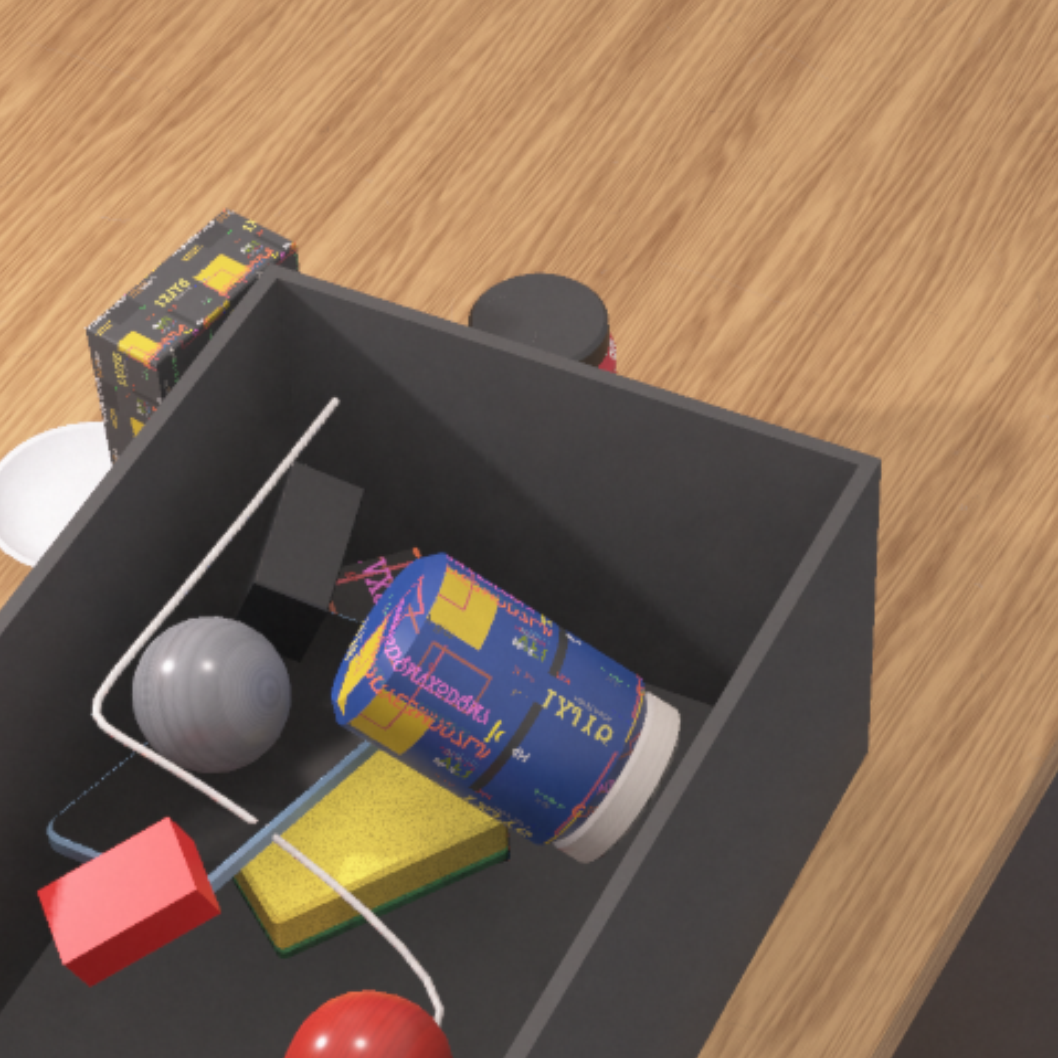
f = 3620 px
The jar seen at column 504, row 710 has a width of 0.07 meters.
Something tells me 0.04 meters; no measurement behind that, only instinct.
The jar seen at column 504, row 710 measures 0.07 meters across.
